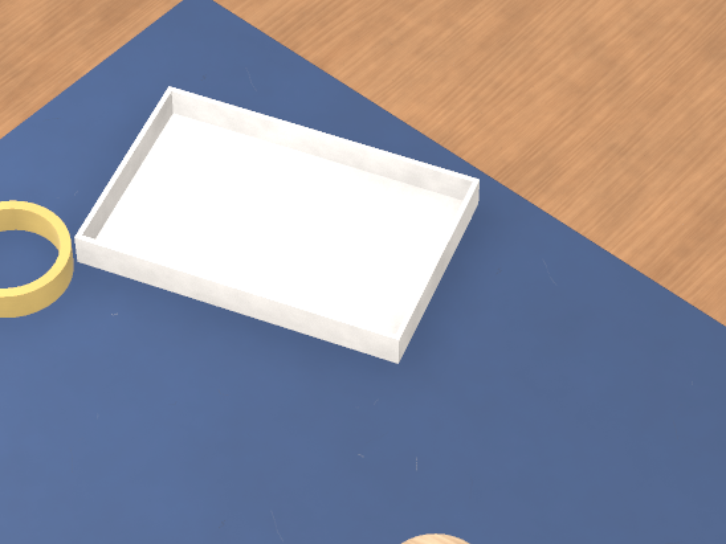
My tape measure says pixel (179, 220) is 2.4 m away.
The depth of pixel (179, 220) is 2.4 m.
